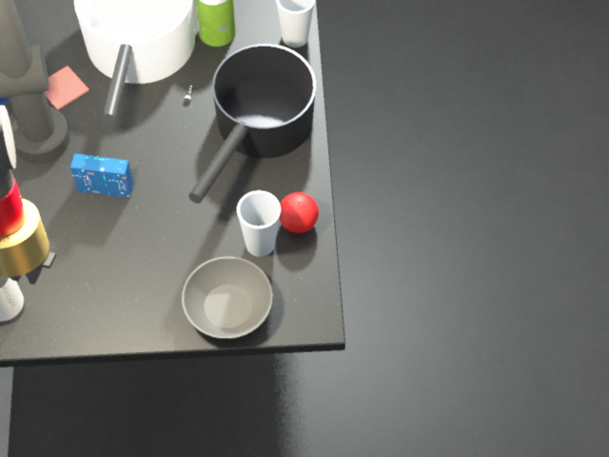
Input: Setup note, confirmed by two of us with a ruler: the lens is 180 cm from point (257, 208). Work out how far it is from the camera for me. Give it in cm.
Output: 180
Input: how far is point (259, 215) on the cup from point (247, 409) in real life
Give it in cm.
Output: 91
